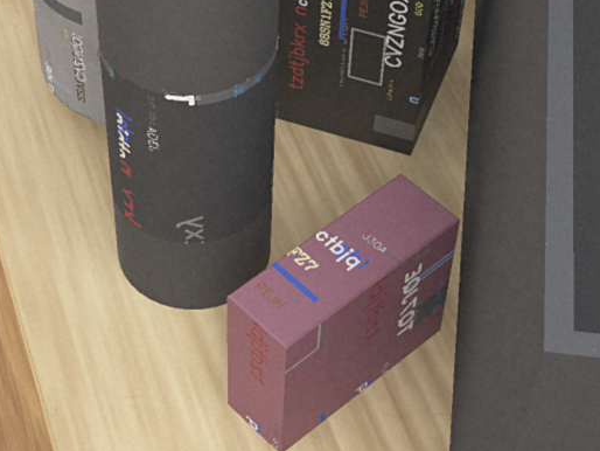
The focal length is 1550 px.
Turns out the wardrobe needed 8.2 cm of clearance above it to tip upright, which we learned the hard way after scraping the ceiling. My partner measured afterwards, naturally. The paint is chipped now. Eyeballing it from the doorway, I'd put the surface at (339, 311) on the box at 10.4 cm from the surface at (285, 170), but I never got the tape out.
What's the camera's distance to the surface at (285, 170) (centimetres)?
63.3 cm
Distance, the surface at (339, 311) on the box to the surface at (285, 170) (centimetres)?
13.7 cm
